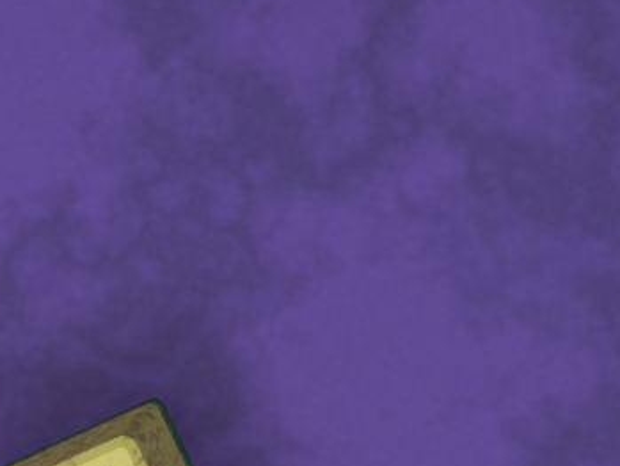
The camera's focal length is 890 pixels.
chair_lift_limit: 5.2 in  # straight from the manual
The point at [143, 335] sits 9.5 in from the camera.
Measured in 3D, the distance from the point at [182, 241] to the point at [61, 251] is 1.3 in.
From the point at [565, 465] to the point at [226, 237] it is 4.3 in.
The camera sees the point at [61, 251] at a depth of 9.5 in.
